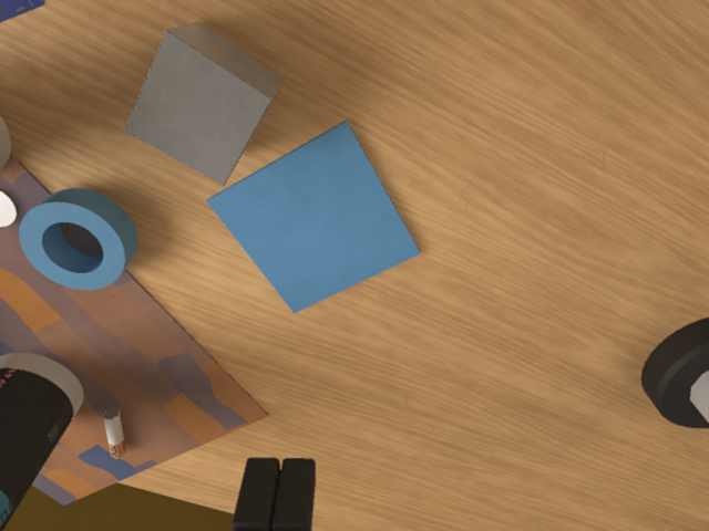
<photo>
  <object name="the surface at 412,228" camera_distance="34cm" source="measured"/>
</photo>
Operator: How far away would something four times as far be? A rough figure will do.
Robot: 136cm
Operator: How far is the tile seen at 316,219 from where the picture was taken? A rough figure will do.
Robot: 33cm
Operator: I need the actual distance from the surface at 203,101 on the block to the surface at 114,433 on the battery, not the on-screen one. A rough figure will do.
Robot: 33cm
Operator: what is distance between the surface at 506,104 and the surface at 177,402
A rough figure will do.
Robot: 36cm
